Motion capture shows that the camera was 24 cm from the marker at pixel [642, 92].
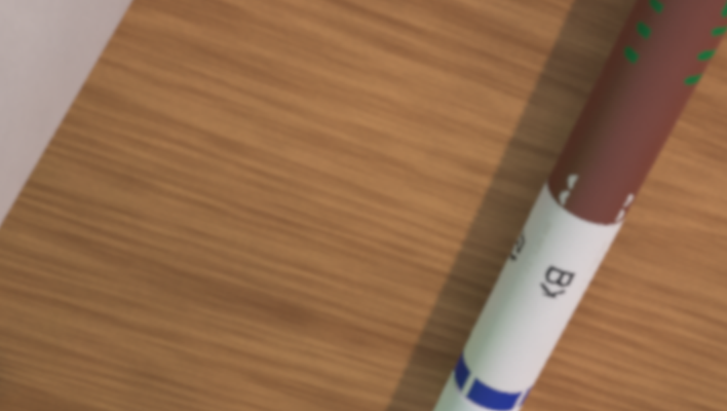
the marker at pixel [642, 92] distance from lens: 24 cm
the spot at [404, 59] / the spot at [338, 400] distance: 10.2 cm
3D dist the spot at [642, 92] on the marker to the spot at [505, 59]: 3.3 cm
